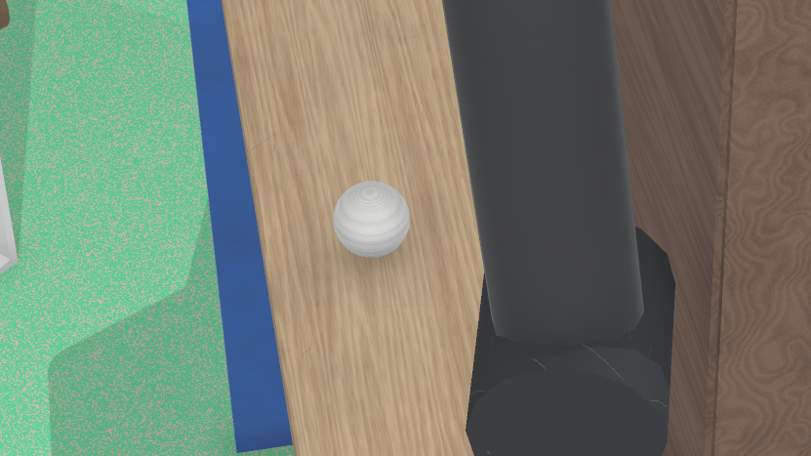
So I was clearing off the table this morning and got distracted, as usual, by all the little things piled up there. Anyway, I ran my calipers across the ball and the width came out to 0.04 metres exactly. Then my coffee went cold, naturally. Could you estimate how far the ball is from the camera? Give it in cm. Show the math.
True size ≈ 4.0 cm, as given
Edge pixels: (334, 219), (409, 219)
Apparent size = 409 - 334 = 75 px
Focal length ≈ 2990 px
Distance from the camera = focal length · true size / apparent size = 2990 · 4.0 / 75 = 159.5 cm
